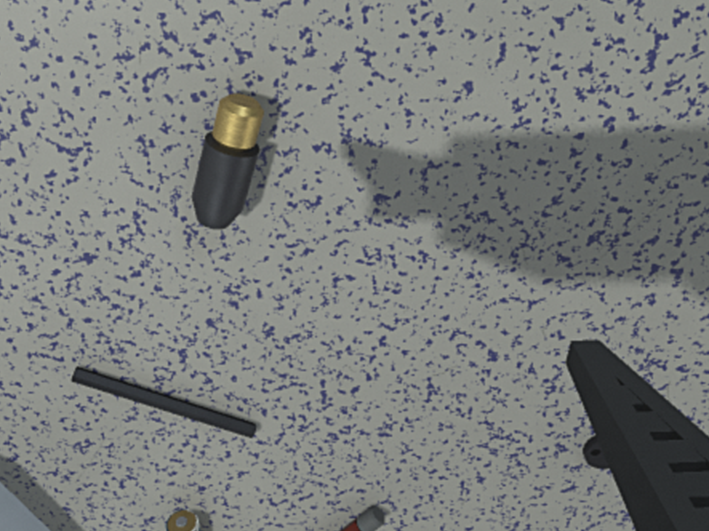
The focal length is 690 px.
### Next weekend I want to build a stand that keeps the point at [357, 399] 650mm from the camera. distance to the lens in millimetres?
roughly 278mm

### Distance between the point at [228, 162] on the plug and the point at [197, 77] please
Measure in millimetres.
roughly 27mm

